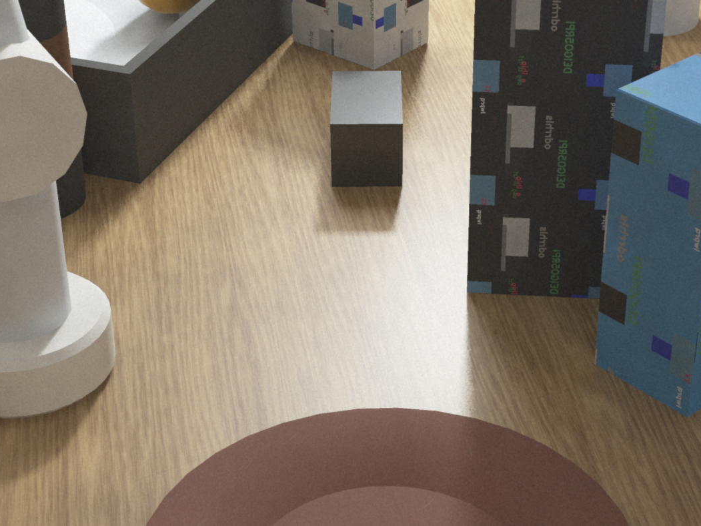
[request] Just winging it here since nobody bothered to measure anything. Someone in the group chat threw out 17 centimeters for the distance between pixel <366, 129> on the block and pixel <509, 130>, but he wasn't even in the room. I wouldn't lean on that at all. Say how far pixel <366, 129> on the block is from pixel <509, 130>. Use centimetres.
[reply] 15.7
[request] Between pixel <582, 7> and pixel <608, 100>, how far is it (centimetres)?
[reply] 5.3
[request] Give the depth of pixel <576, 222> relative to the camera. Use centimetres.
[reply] 87.9
